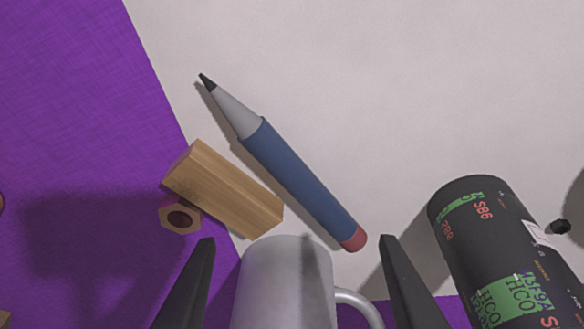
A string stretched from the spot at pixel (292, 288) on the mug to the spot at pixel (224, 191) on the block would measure 7 cm.
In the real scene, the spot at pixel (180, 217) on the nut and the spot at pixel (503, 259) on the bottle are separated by 19 cm, point to point.
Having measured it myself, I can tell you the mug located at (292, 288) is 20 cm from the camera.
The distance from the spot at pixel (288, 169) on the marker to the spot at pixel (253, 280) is 8 cm.
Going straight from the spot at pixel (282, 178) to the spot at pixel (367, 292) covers 15 cm.
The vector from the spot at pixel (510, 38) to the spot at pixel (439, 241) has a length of 11 cm.
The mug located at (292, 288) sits 20 cm from the camera.
